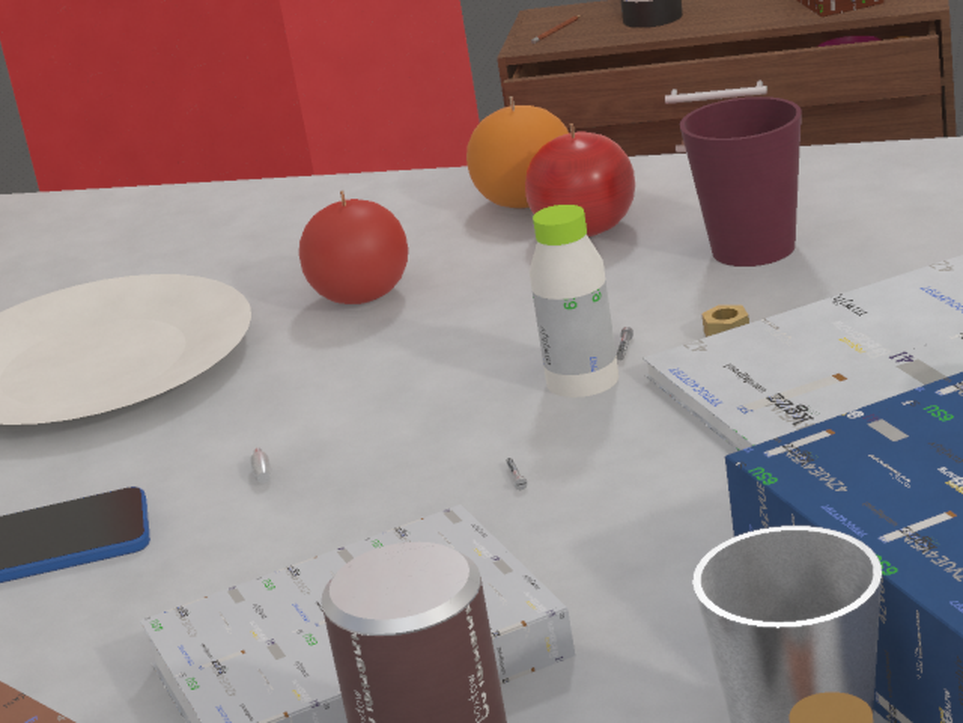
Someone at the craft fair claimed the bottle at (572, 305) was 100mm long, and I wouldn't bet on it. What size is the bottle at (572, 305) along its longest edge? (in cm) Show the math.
Depth ≈ 118.8 cm
Edge pixels: (557, 205), (584, 394)
Size in the image = √((584 − 557)² + (394 − 205)²) = 191 px
Focal length ≈ 2010 px
True size = depth × size in the image ÷ focal length = 118.8 × 191 ÷ 2010 = 11.3 cm
